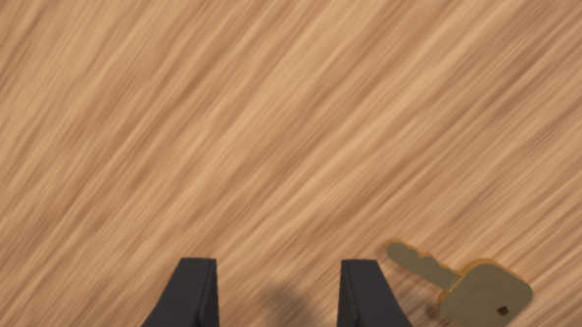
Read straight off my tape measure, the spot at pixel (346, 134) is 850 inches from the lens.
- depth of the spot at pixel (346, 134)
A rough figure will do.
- About 5 inches, going by the photo. Is 850 inches a typo?
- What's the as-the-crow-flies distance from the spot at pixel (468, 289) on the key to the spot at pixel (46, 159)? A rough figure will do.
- 5 inches.
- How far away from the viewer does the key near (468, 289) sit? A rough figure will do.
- 6 inches.
